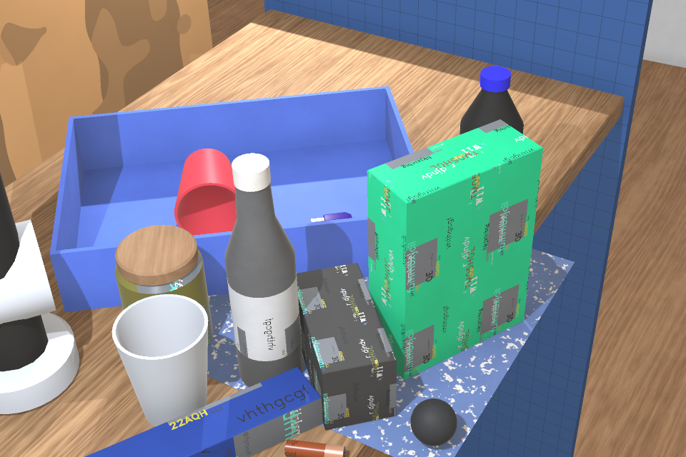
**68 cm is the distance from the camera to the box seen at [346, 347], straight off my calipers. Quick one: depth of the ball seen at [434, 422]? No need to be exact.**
~66 cm

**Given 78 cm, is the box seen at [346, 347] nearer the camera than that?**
Yep

